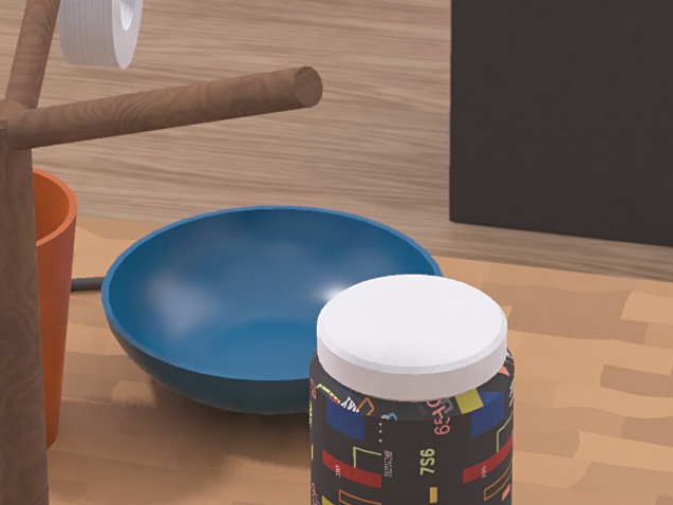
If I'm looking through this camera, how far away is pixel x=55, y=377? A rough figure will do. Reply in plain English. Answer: Approximately 163 cm.
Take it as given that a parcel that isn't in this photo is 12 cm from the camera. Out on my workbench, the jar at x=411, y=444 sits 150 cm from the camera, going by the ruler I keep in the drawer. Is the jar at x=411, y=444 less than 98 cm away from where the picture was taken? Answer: no
